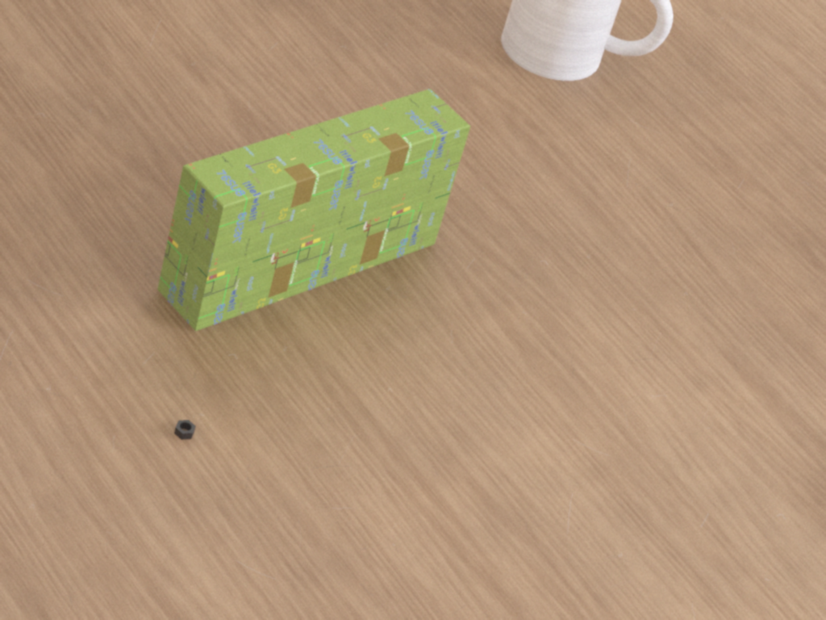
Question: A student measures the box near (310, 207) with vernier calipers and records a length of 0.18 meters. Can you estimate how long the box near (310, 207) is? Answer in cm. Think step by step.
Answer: True size = 18.0 cm (given)
No estimate is needed, so the answer is 18.0 cm.
